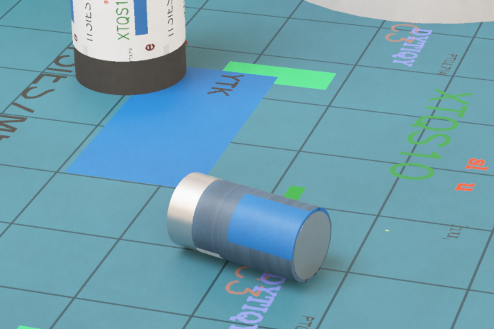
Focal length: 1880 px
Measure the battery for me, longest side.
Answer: 5.5 centimetres
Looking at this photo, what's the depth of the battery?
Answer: 62 centimetres
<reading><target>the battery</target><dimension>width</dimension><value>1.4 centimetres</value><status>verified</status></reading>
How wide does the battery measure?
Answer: 1.4 centimetres
